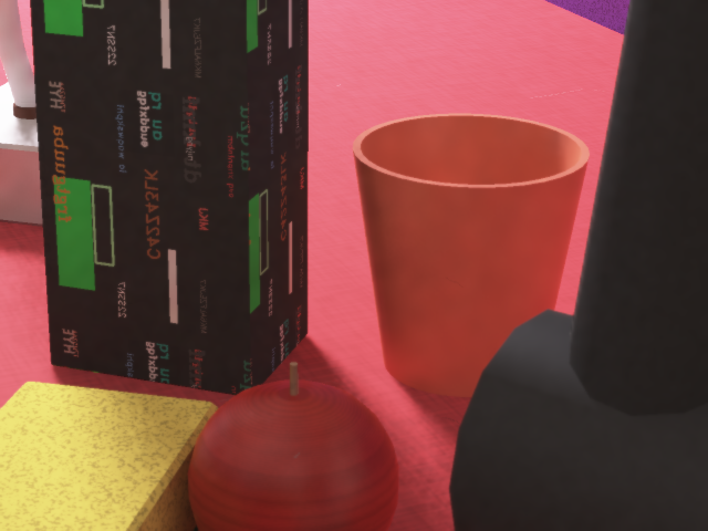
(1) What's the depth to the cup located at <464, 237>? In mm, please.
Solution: 646 millimeters
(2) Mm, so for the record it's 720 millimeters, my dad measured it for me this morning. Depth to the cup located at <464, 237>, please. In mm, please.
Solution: 720 millimeters
